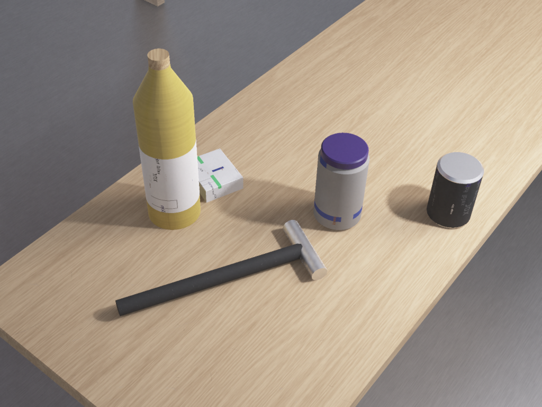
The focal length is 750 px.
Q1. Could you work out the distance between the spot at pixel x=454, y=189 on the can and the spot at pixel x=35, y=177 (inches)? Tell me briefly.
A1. I'd say 63.2 inches.

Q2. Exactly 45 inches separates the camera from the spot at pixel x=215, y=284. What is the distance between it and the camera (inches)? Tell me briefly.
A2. Using the given value, 45 inches.

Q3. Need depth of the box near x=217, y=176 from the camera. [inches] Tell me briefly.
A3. It's 50.7 inches away.

